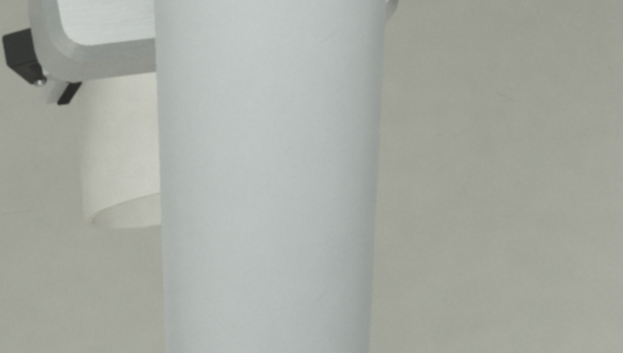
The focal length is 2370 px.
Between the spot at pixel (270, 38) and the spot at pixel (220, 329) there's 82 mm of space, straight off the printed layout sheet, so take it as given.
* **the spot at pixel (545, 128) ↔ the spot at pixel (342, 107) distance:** 709 mm.
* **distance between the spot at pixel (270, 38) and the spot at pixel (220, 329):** 82 mm.
